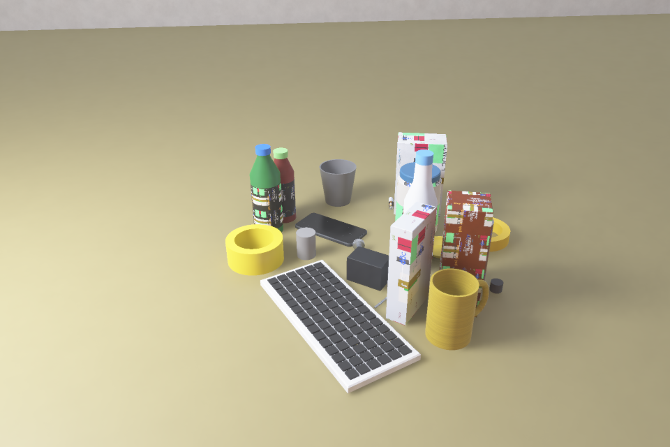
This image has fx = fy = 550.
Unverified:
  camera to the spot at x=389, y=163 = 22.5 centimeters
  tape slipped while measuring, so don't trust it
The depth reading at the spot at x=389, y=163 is 148.2 centimeters.
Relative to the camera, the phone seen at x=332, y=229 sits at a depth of 116.8 centimeters.
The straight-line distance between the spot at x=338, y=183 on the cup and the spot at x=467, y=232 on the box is 44 centimeters.
